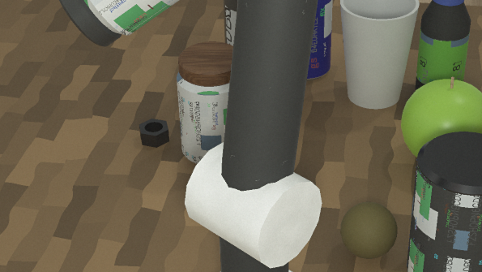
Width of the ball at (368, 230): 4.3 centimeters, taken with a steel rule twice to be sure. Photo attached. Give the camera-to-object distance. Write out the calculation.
Actual size = 4.3 cm (from the question)
Edge pixels: (340, 230), (396, 230)
Size in the image = 396 - 340 = 56 px
Focal length ≈ 960 px
Depth = focal length · actual size / size in the image = 960 · 4.3 / 56 = 73.7 cm
